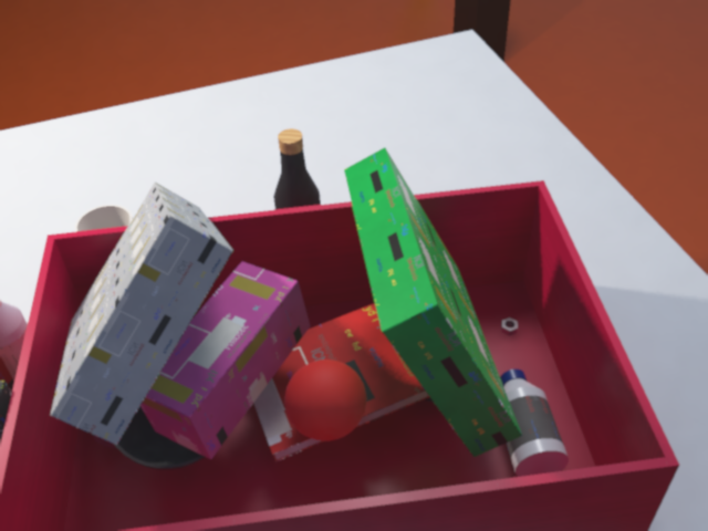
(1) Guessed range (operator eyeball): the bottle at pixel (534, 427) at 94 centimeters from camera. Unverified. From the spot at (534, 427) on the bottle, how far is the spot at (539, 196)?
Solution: Around 28.7 centimeters.
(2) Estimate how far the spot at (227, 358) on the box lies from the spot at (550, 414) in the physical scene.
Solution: Around 36.1 centimeters.
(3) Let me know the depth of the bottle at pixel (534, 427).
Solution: Around 84.8 centimeters.
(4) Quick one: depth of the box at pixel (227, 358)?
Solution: Around 77.6 centimeters.
